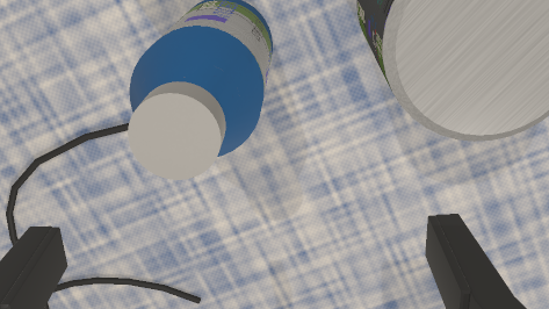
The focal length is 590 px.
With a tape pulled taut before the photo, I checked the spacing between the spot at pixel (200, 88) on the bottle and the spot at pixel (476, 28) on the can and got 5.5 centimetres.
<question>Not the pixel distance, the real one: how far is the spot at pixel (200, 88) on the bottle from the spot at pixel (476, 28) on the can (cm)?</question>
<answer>5.5cm</answer>
